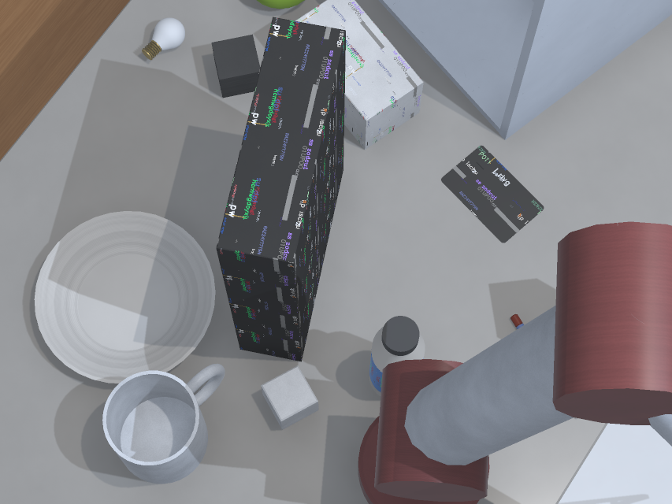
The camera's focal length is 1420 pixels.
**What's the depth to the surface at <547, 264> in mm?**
1307 millimetres

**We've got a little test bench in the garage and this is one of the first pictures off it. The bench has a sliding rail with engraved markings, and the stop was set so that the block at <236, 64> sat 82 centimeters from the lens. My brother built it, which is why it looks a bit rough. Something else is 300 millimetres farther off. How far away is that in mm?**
1120 millimetres

